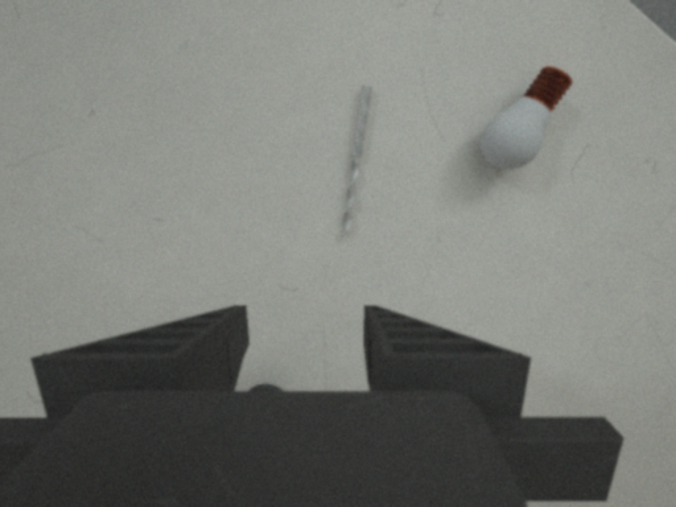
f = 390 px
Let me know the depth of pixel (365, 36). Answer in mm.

138 mm

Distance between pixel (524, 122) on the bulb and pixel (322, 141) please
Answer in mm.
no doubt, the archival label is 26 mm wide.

71 mm

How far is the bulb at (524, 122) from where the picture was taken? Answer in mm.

129 mm

